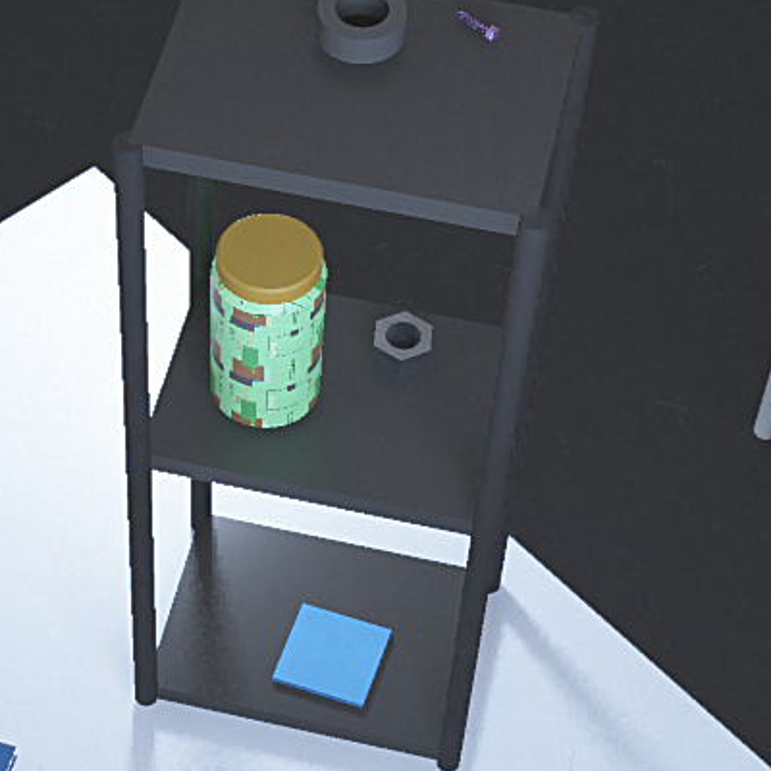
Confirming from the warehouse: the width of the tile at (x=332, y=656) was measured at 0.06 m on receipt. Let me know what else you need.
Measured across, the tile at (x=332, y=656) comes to 0.06 m.
